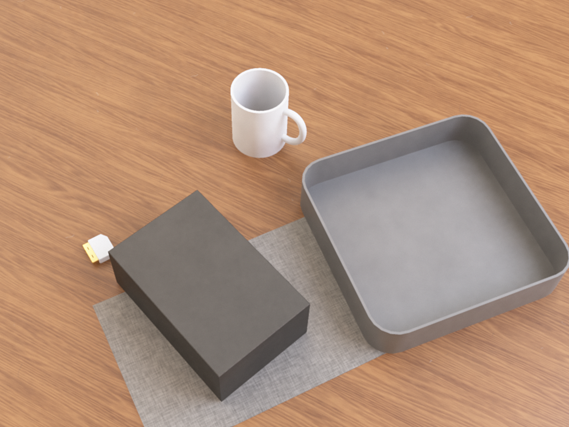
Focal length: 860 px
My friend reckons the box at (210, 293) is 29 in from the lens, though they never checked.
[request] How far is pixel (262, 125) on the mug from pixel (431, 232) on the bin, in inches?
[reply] approx. 11 in
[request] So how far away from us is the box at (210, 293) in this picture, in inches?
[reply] approx. 41 in
